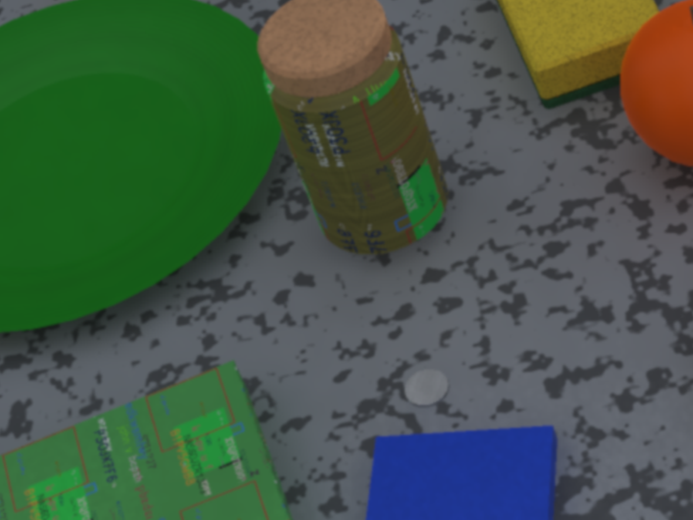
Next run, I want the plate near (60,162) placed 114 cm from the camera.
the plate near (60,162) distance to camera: 110 cm
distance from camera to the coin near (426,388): 94 cm
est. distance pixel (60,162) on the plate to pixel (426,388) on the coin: 26 cm
